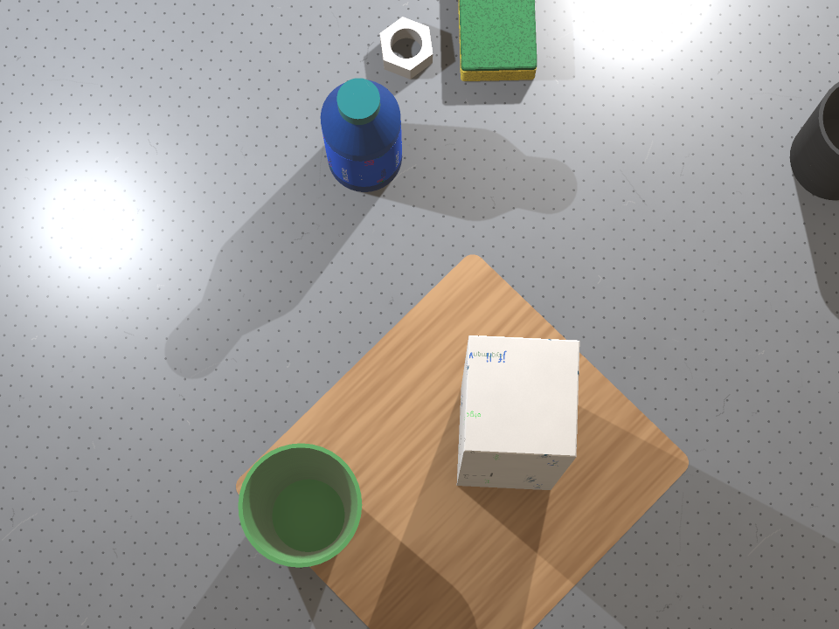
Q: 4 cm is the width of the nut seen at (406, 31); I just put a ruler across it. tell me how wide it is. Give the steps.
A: Physical span = 4.0 cm, as given
There's nothing to calculate: the width is 4.0 cm.
